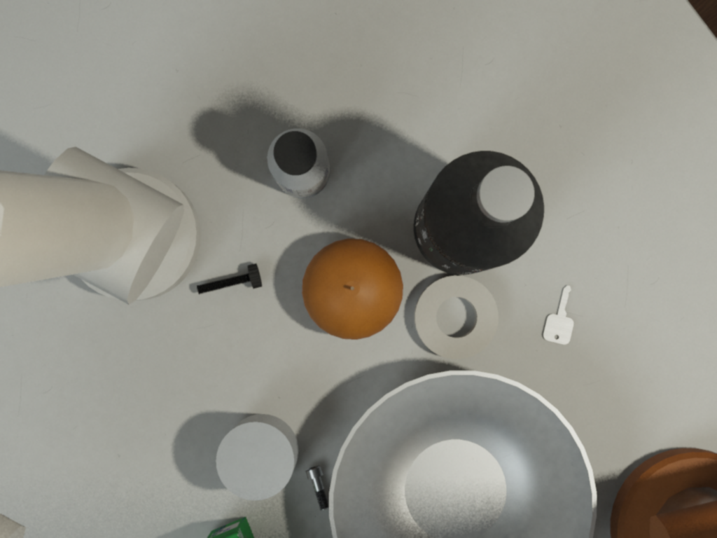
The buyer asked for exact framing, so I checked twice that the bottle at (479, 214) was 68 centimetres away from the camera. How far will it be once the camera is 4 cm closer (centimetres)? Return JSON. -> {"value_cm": 64}
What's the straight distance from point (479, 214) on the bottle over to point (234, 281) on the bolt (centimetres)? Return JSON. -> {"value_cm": 29.2}
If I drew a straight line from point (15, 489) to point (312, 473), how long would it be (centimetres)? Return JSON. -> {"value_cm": 22.4}
